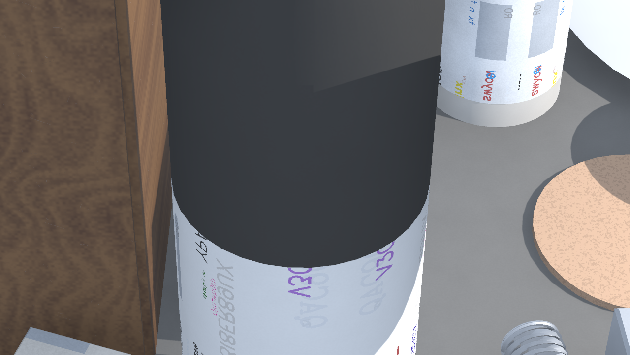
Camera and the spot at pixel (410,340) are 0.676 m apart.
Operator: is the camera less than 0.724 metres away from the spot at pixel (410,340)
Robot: Yes.
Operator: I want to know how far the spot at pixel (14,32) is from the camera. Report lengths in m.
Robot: ~0.653 metres.
